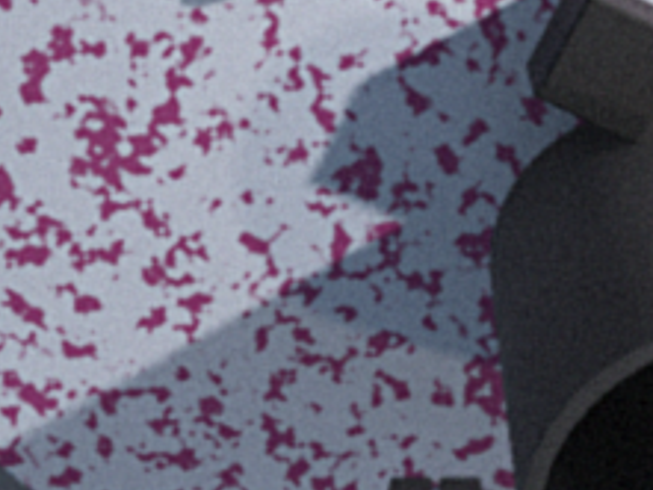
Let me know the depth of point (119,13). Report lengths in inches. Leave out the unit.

12.6

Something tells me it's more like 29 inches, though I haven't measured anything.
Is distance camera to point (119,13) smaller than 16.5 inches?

yep

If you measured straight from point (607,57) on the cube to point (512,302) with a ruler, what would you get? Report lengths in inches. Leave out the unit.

2.1

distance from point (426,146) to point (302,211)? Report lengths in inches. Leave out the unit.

1.2

